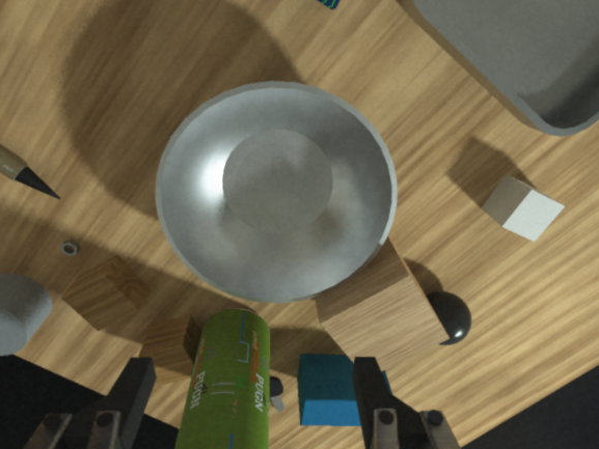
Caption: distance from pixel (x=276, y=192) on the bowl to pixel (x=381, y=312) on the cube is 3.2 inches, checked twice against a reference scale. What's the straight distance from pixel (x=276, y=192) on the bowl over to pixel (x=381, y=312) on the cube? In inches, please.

3.2 inches

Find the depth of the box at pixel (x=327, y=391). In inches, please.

about 9.2 inches

